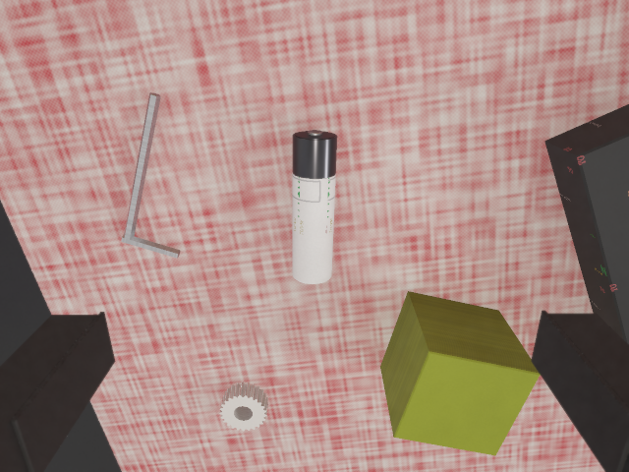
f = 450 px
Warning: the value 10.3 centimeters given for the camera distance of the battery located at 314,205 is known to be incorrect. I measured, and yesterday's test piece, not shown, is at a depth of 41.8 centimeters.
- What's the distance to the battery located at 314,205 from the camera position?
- 18.8 centimeters
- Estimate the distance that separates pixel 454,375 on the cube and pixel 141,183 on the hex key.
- 15.6 centimeters
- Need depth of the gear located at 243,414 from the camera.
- 25.1 centimeters
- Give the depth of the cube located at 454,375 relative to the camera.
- 18.5 centimeters
